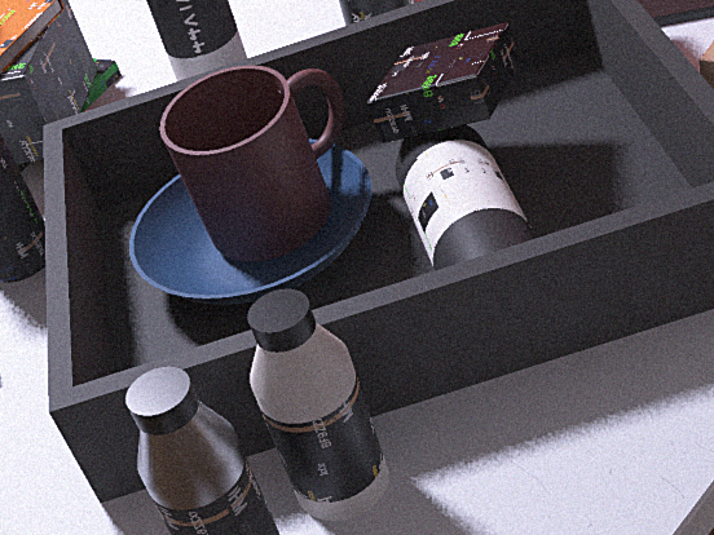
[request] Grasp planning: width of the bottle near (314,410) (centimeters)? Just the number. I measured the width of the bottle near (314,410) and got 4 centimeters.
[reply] 4
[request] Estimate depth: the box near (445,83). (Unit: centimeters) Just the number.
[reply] 63
